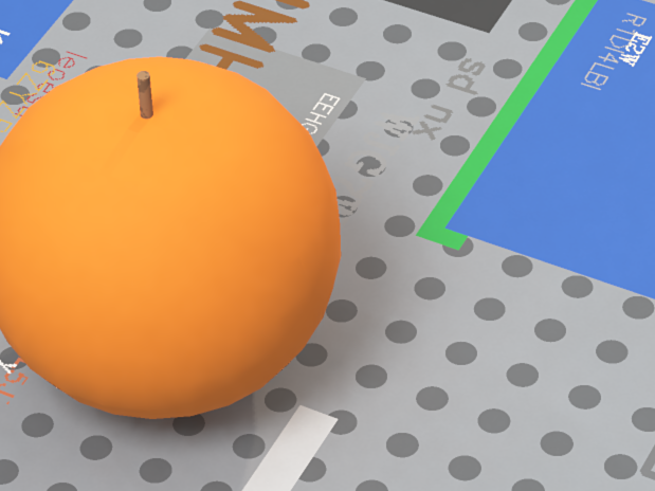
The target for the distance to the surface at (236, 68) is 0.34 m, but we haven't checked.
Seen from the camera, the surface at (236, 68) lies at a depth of 0.7 m.
